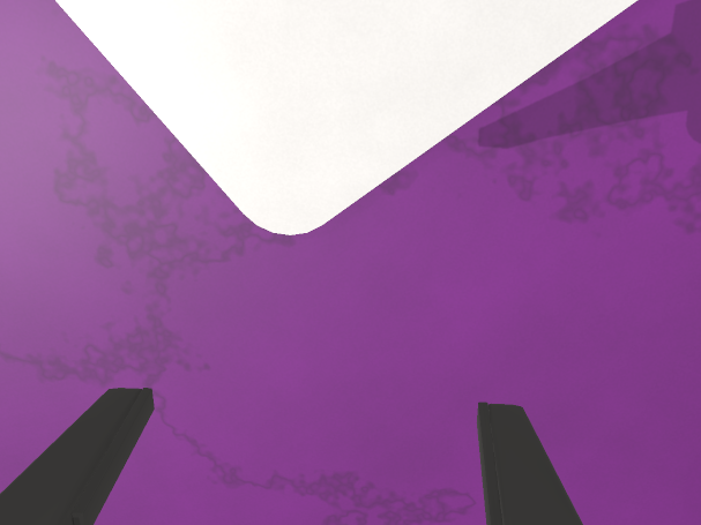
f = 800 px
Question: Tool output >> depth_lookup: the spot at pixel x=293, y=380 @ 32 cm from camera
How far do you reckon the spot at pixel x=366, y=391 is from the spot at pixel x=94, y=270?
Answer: 11.5 cm

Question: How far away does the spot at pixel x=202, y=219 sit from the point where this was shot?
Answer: 29.5 cm

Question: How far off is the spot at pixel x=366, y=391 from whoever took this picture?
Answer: 31.8 cm

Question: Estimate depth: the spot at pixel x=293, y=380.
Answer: 32 cm

